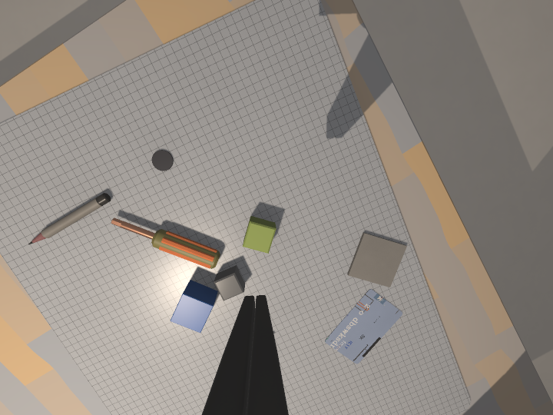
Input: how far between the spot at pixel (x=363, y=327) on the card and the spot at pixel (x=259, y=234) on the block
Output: 177 mm
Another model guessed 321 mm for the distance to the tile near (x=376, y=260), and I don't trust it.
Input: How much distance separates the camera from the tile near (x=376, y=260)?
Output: 340 mm
